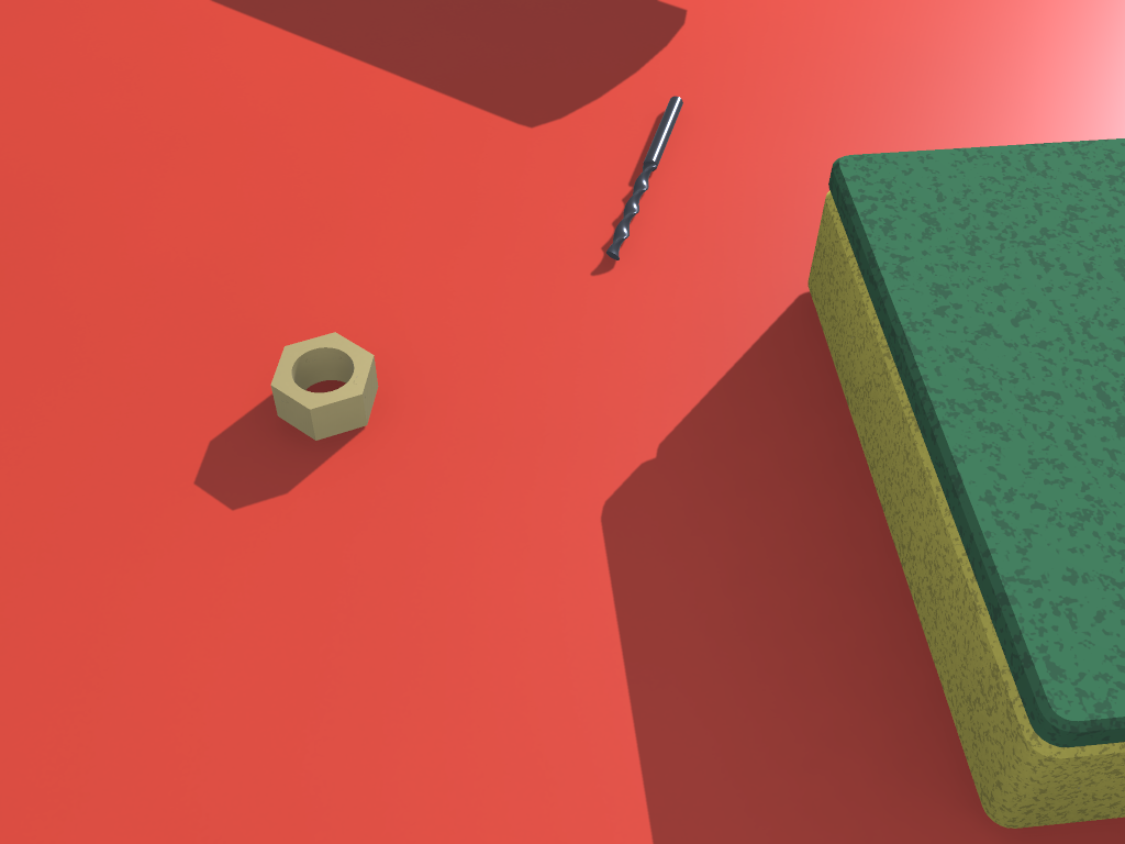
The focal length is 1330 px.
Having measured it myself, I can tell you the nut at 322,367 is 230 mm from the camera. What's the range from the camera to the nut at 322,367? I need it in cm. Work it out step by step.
Depth ≈ 23.0 cm (given)
Answer: 23.0 cm
